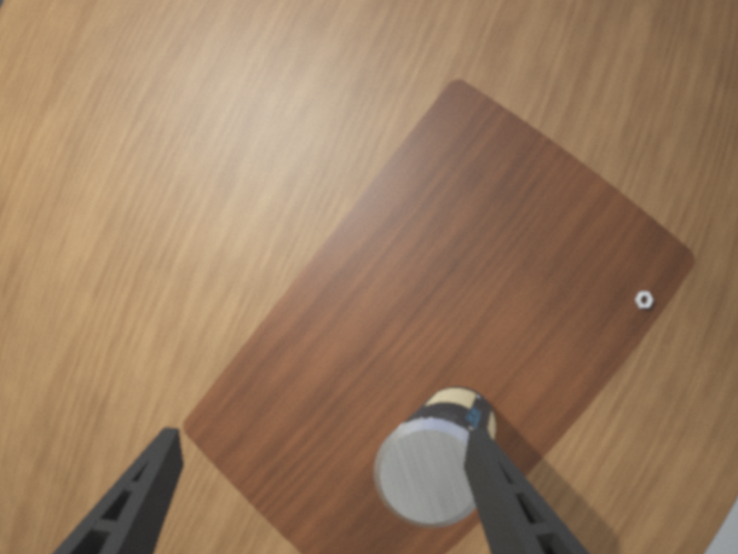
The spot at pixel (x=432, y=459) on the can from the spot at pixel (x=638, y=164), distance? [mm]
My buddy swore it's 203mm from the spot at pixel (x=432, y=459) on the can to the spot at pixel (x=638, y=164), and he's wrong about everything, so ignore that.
251mm
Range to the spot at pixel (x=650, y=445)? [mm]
326mm
